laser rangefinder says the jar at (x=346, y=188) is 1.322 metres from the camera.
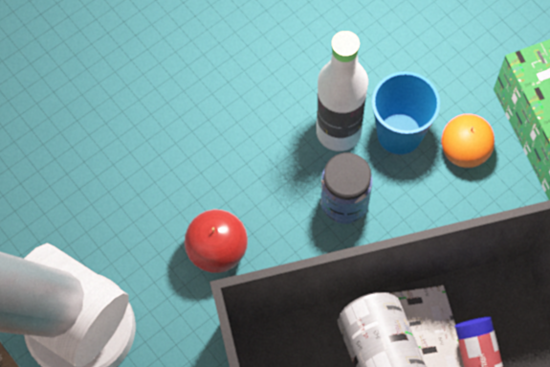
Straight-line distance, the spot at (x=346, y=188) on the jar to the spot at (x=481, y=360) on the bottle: 0.259 metres.
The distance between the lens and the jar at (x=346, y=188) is 1.322 metres.
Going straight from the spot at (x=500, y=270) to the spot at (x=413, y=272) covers 0.122 metres.
